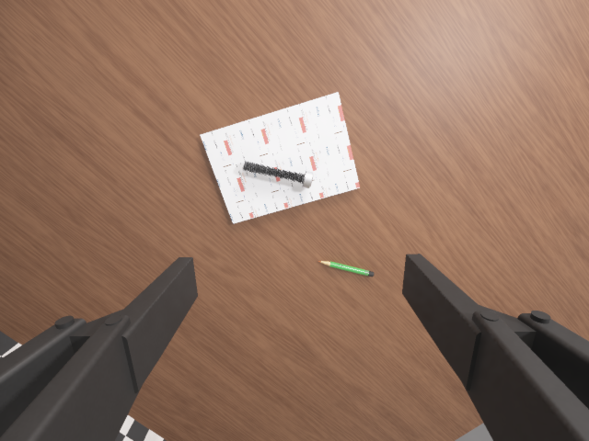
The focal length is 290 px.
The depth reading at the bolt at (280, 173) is 411 millimetres.
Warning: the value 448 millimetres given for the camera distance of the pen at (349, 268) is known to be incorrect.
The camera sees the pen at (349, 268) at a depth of 478 millimetres.
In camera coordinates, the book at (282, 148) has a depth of 418 millimetres.
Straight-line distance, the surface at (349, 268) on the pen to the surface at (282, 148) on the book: 223 millimetres.
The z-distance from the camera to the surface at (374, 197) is 452 millimetres.
